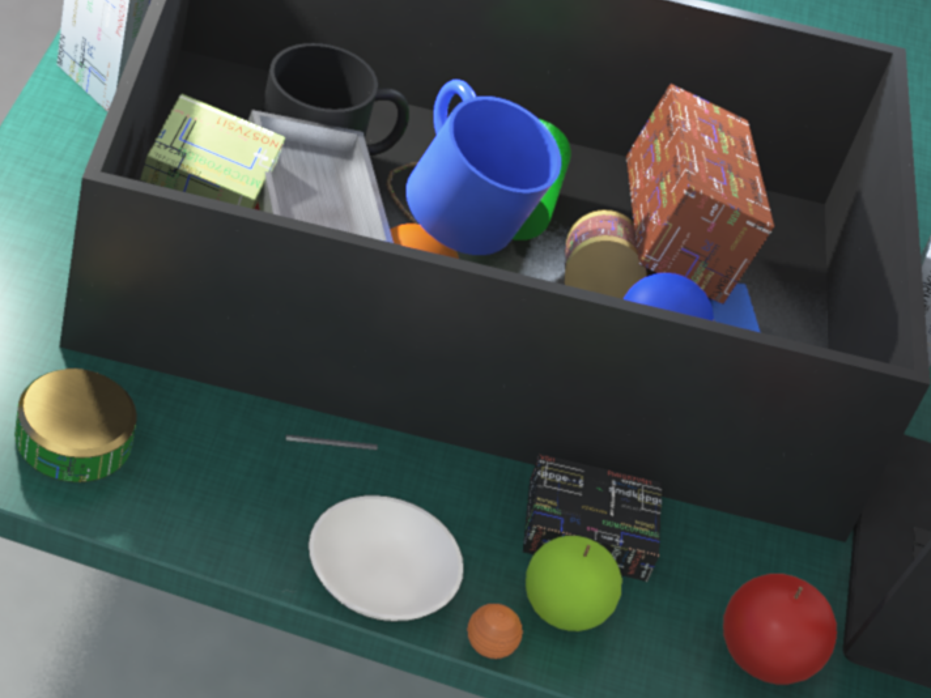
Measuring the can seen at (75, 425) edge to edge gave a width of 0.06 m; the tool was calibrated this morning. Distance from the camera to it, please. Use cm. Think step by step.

Real size = 6.0 cm (your figure)
Edges: (17, 415), (132, 435)
Size in the image = √((132 - 17)² + (435 - 415)²) = 117 px
Focal length ≈ 2140 px
Distance from the camera = focal length · real size / size in the image = 2140 · 6.0 / 117 = 109.7 cm
